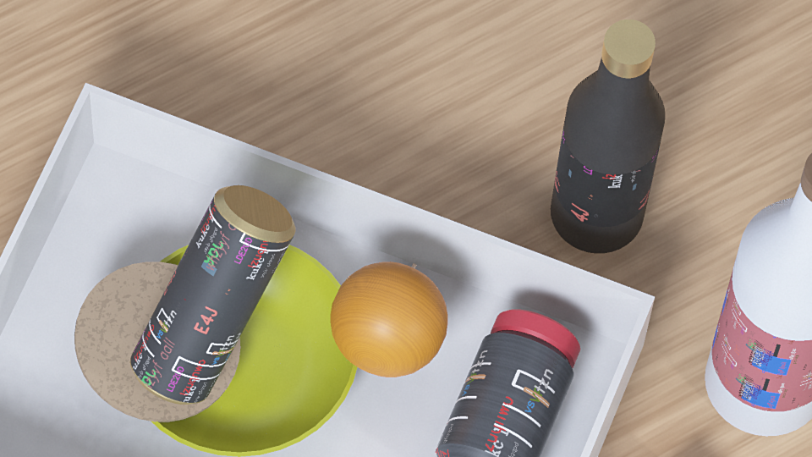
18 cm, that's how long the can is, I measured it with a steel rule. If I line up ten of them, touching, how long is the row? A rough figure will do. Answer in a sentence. That would be 180 cm.
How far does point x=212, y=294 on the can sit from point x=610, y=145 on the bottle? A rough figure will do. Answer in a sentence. It comes to 33 cm.
